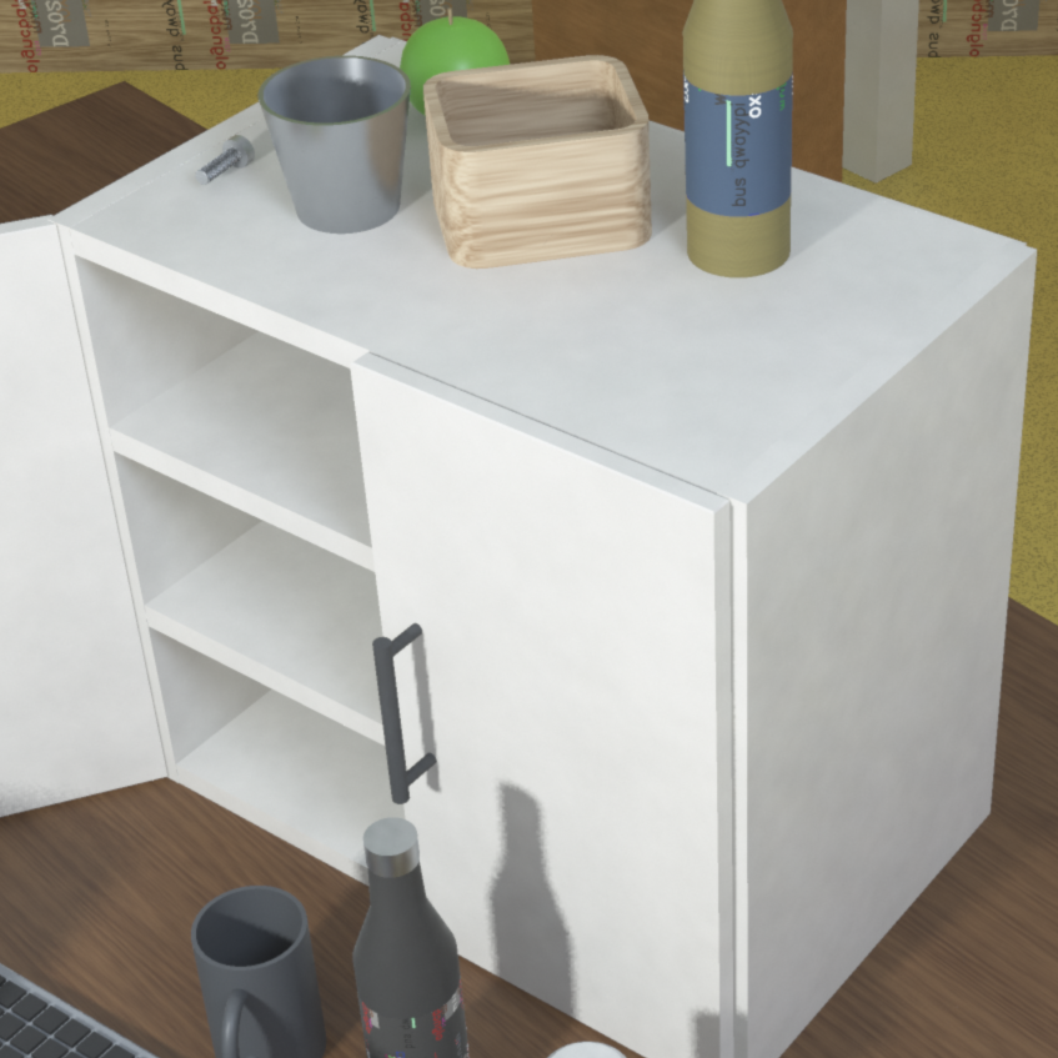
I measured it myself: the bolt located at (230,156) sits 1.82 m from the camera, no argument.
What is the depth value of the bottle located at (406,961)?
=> 1.68 m
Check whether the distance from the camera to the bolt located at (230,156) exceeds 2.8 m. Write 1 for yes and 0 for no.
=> 0
